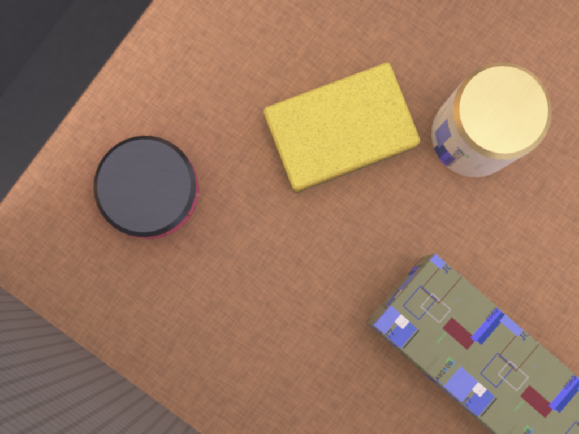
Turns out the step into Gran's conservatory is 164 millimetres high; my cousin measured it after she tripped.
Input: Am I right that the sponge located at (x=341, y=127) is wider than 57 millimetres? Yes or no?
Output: yes
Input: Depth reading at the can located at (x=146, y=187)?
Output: 738 millimetres
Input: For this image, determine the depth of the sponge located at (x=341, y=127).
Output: 751 millimetres
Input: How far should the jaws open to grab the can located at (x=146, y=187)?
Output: 86 millimetres
